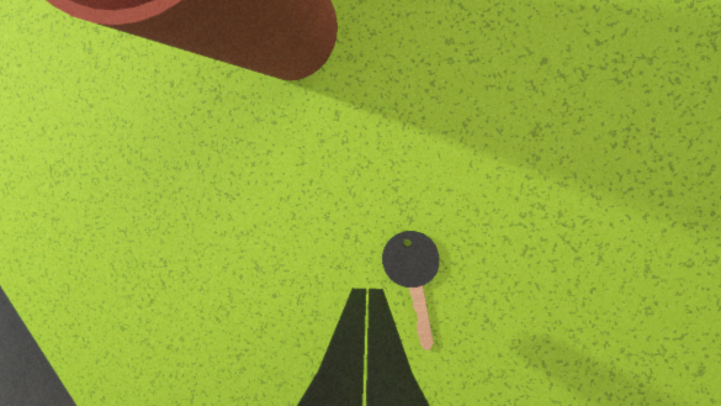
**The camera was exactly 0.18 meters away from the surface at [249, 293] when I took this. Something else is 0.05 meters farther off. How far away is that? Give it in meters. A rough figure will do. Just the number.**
0.23

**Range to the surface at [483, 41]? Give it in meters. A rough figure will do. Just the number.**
0.14

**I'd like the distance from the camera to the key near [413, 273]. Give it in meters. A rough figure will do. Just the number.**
0.16

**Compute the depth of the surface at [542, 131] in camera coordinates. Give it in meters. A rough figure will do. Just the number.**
0.14

